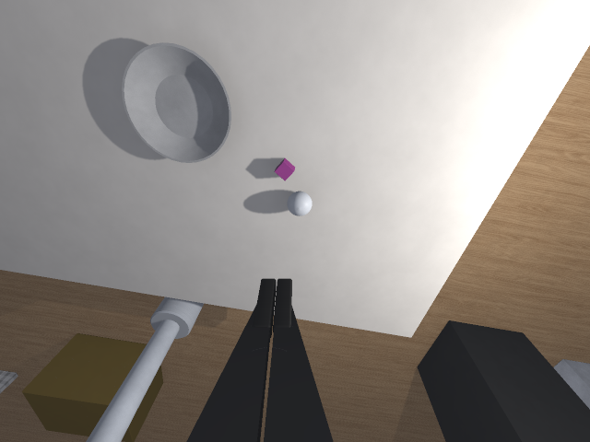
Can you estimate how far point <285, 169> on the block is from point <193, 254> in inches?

I'd say 10.1 inches.

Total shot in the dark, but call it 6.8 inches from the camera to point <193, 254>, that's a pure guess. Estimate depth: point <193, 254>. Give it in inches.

About 18.9 inches from the camera.

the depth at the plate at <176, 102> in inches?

Somewhere near 13.8 inches.

